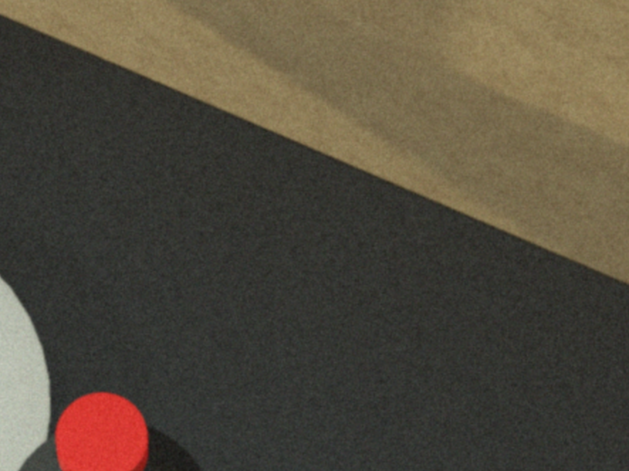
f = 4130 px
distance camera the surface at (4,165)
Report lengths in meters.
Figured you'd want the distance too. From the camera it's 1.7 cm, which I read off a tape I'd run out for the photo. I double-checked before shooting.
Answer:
It looks closer to 1.7m, so I'd double-check that 1.7 cm.
